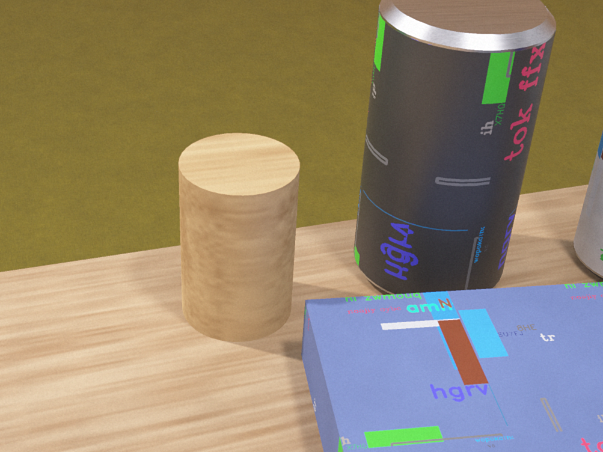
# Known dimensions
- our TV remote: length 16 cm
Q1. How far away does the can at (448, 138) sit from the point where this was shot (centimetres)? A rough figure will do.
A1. 35 cm, roughly.

